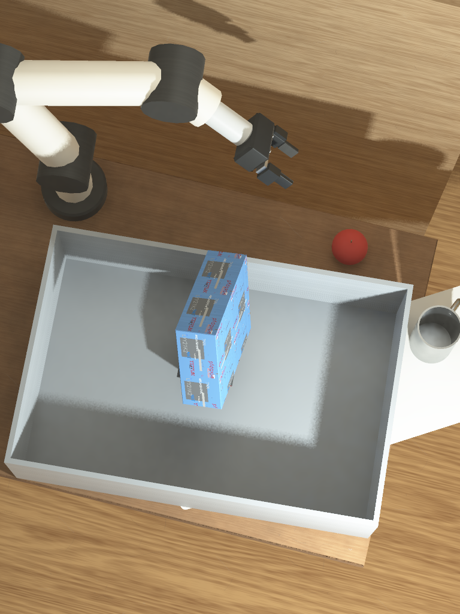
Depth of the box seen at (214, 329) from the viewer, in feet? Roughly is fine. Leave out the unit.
8
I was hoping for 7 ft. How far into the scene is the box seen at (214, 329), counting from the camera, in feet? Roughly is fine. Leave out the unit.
8
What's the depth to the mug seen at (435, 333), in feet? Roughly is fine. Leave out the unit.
9
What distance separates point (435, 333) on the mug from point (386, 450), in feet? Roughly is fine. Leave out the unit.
1
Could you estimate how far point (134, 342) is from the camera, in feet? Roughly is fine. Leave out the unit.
9
